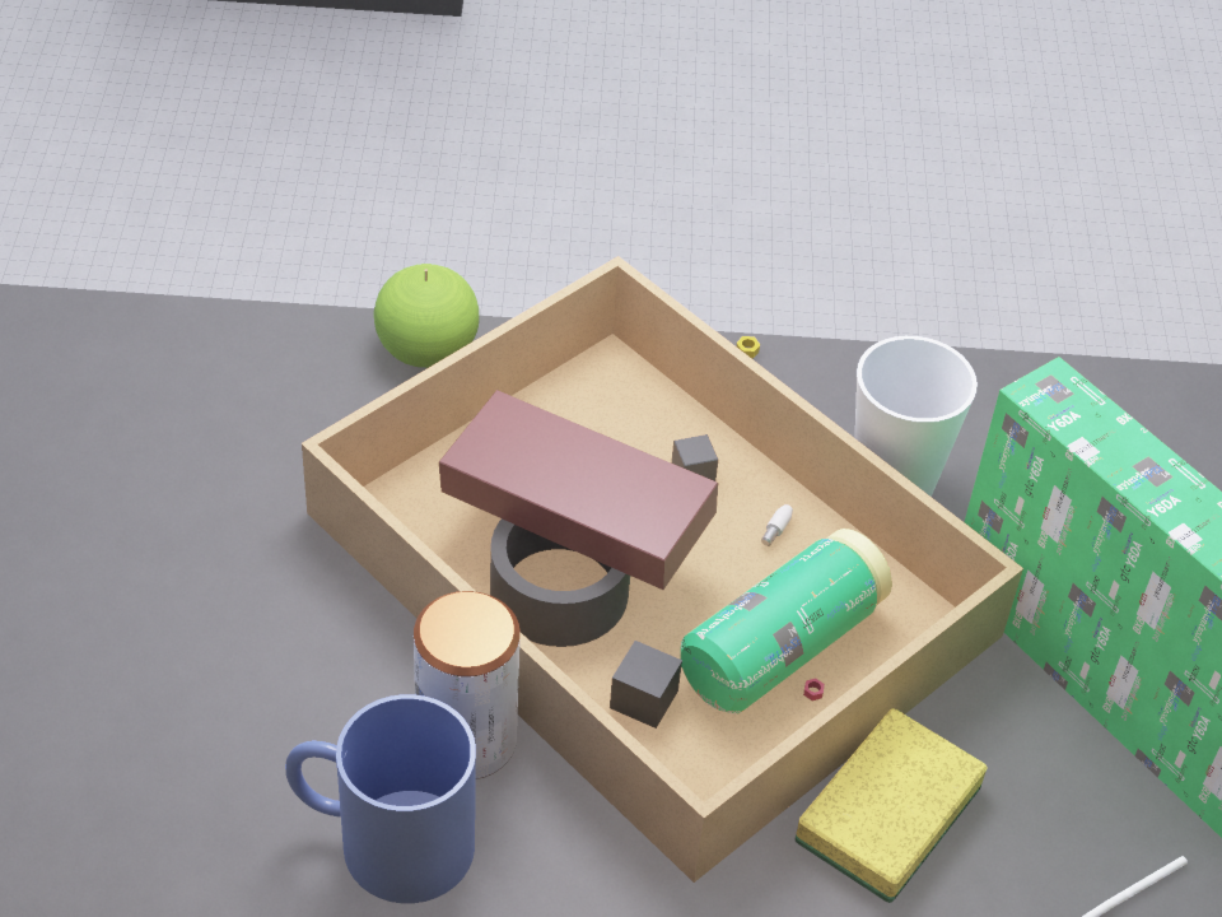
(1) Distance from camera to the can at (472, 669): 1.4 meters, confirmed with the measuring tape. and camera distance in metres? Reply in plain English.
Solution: The camera is separated from the can at (472, 669) by 1.4 meters.
